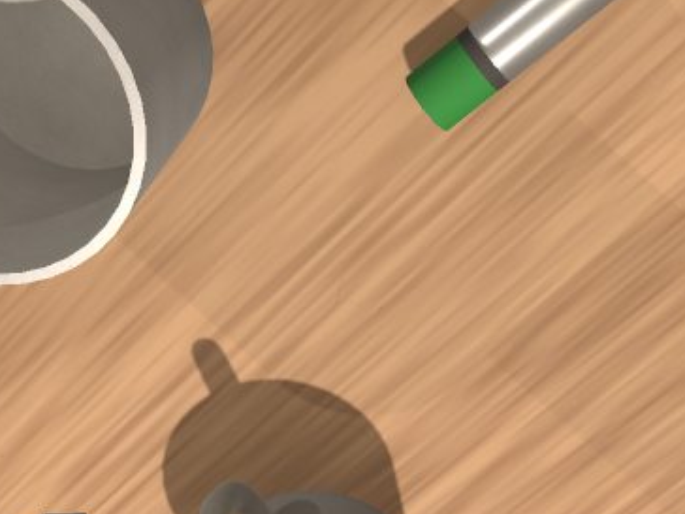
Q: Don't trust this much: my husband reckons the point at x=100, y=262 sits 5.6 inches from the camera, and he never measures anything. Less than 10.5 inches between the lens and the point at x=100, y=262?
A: nope
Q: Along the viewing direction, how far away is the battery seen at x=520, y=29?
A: 12.2 inches
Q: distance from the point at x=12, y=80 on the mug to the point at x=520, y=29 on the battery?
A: 6.3 inches
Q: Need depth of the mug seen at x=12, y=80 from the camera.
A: 13.5 inches
